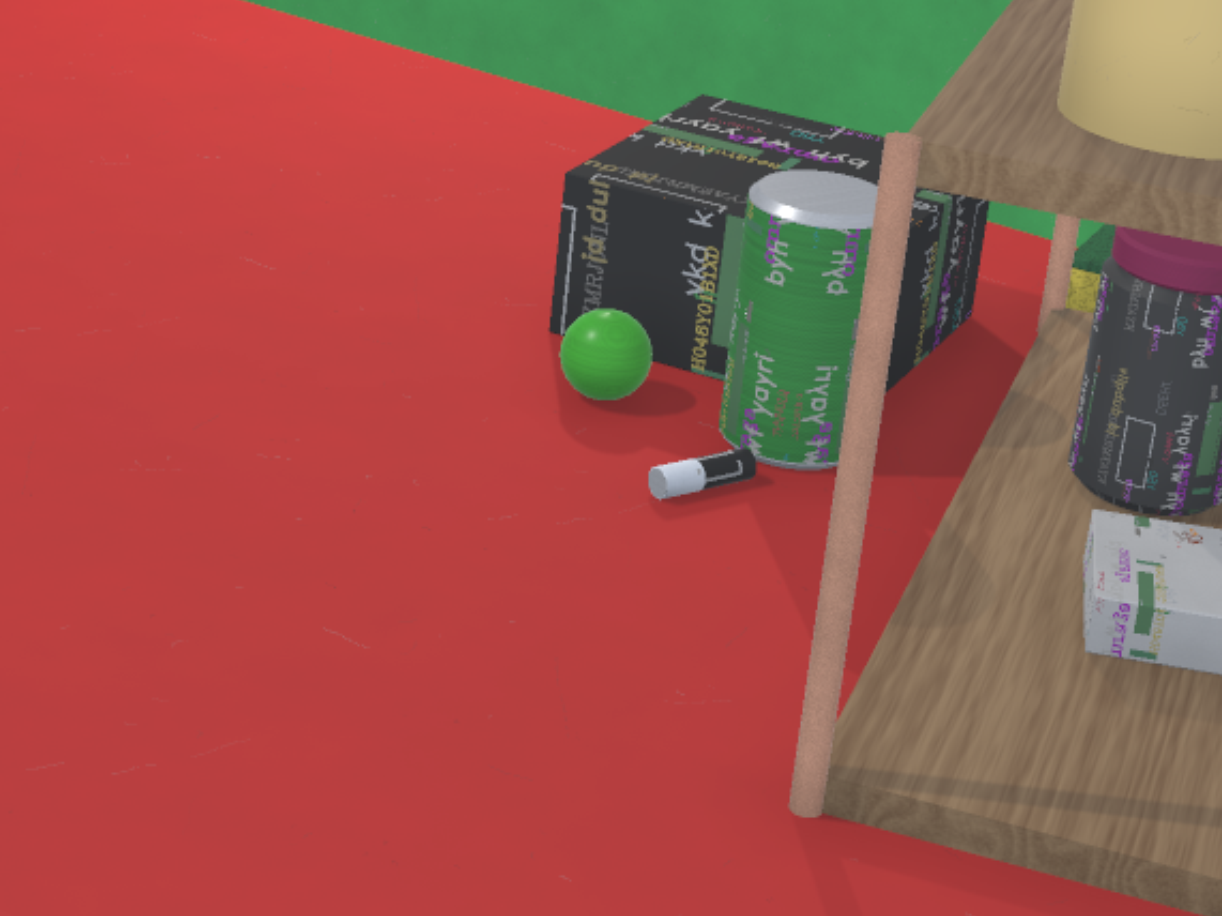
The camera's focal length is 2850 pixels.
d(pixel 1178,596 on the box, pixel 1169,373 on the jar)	12.9 cm
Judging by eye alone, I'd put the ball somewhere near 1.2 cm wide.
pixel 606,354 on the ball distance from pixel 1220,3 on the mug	45.3 cm
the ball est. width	4.1 cm
